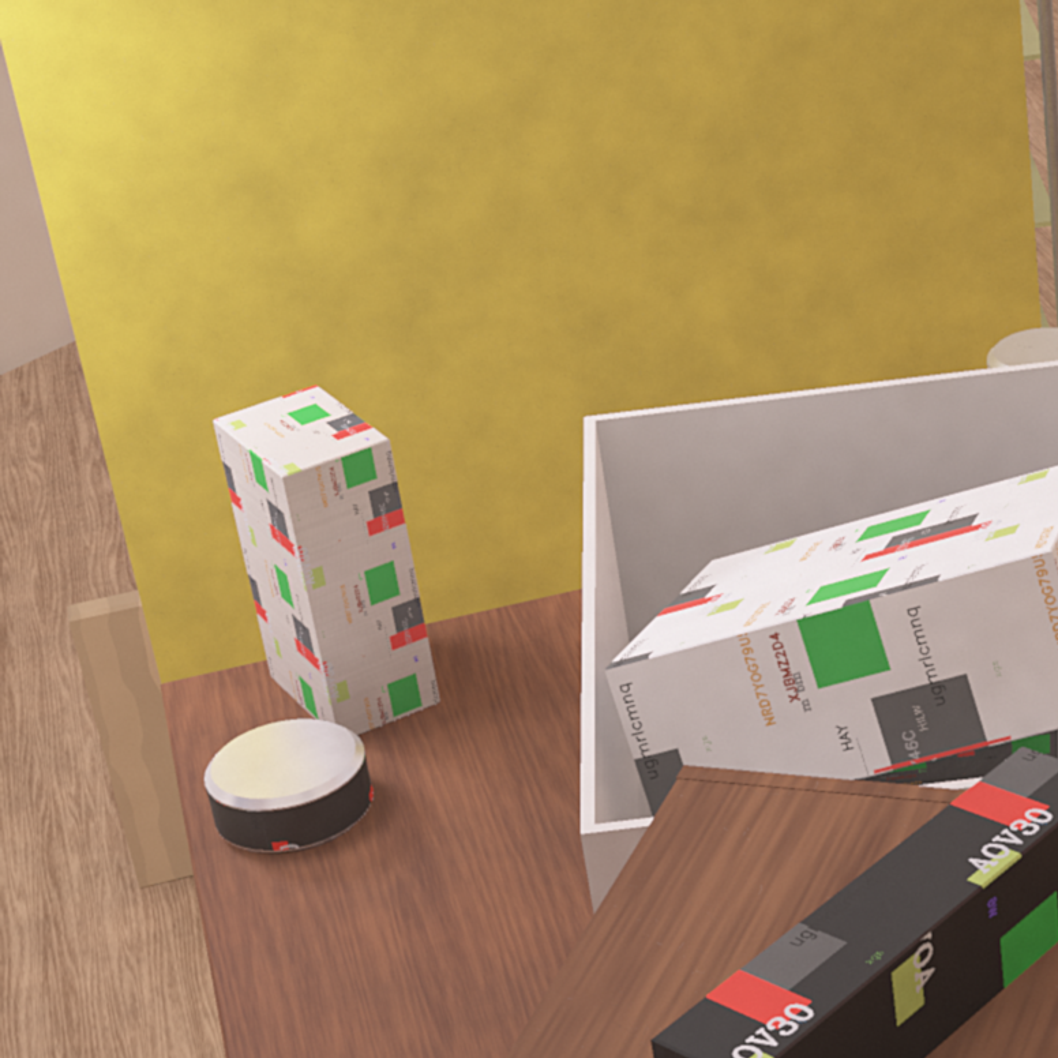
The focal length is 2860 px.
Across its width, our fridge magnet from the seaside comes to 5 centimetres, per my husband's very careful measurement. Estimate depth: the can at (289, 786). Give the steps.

Physical span ~ 8.3 cm
Edge pixels: (211, 804), (368, 769)
Apparent span = sqrt((368 - 211)**2 + (804 - 769)**2) = 161 px
Depth = focal length * physical span / apparent span = 2860 * 8.3 / 161 = 147.4 cm
